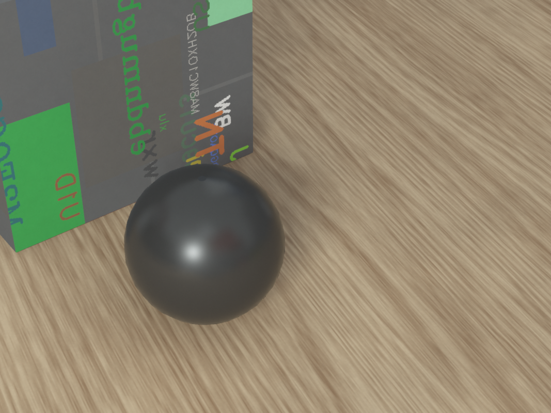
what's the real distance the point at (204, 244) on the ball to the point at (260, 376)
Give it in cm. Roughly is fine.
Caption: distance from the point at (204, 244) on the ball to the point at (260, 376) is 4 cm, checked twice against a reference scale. Based on your figure, 4 cm.
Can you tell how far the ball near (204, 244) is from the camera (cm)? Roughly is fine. It's 26 cm away.
